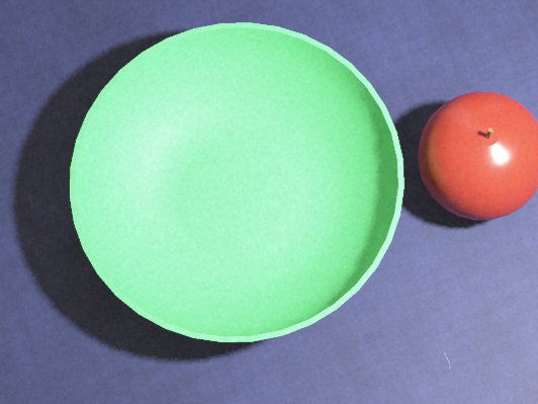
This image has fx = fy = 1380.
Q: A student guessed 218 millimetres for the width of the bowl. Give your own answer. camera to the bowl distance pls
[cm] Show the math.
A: Physical size ≈ 17.8 cm
Edges: (70, 182), (402, 182)
Size in the image = 402 - 70 = 332 px
Depth = focal length · physical size / size in the image = 1380 · 17.8 / 332 = 74.0 cm
